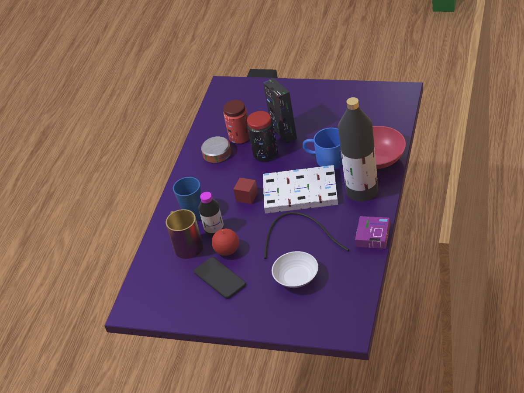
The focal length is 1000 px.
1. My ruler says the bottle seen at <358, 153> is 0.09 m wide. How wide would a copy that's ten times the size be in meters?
0.9 m
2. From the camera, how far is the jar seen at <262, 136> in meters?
roughly 2.93 m
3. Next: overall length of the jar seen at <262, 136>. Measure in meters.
roughly 0.15 m
